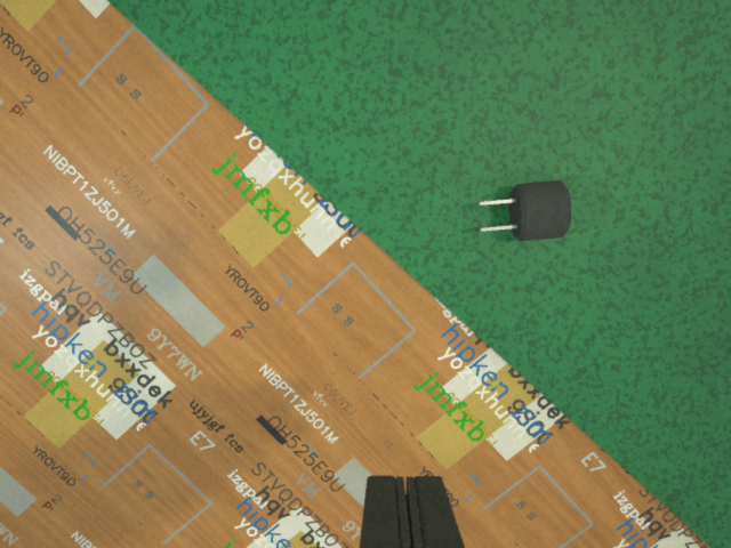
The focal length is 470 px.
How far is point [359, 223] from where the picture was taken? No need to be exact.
About 0.25 metres
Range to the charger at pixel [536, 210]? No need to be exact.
About 0.22 metres
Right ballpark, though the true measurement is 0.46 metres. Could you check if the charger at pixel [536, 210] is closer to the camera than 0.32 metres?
No
